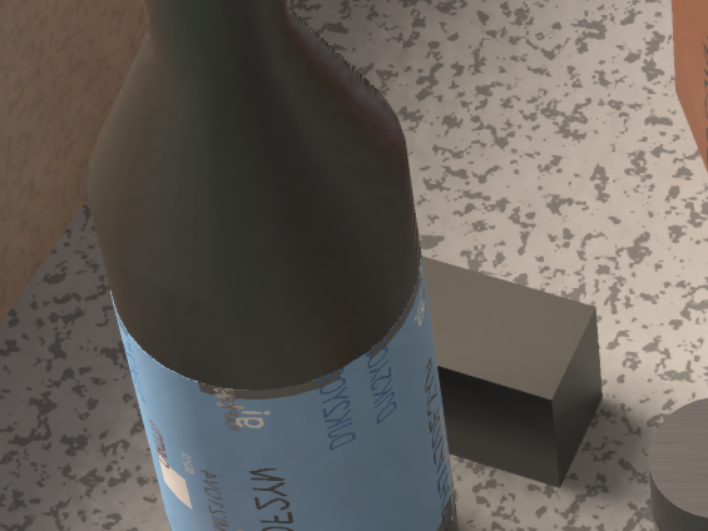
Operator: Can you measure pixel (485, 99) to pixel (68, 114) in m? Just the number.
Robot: 0.128
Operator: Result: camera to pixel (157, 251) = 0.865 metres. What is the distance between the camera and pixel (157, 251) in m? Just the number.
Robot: 0.865
